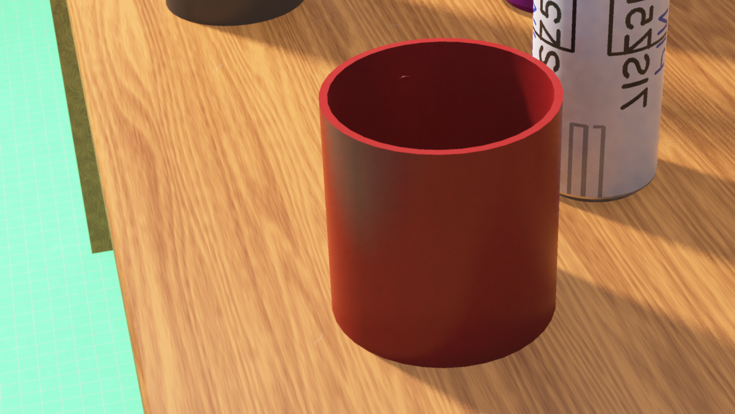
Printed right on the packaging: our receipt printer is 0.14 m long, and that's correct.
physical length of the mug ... 0.12 m.
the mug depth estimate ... 0.49 m.
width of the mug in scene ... 0.08 m.
